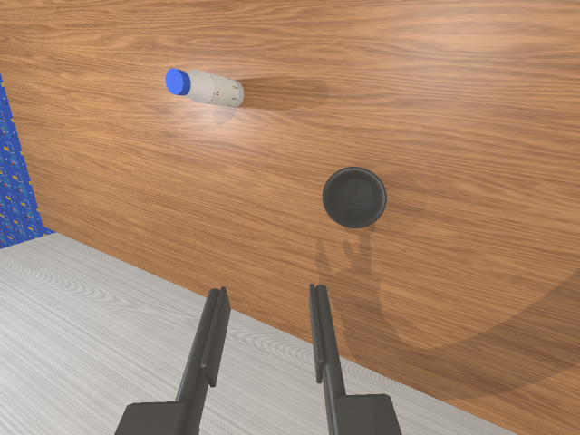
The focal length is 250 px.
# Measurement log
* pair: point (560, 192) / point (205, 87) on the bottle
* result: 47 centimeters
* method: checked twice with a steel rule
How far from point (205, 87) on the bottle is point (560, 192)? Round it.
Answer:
47 centimeters
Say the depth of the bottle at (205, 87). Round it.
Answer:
34 centimeters
